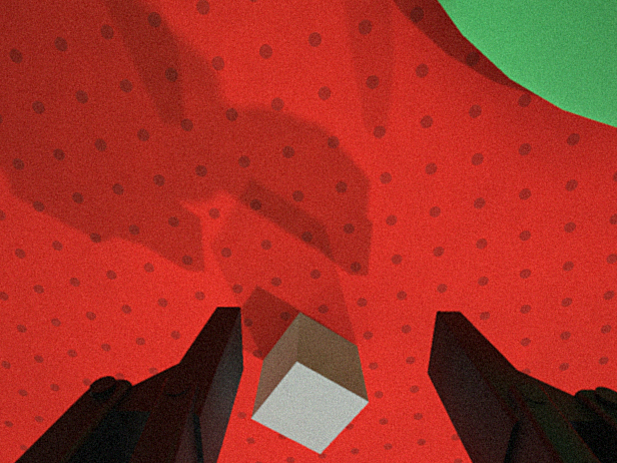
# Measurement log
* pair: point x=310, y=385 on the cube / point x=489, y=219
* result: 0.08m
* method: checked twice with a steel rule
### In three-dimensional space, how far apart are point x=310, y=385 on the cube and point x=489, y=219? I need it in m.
0.08m

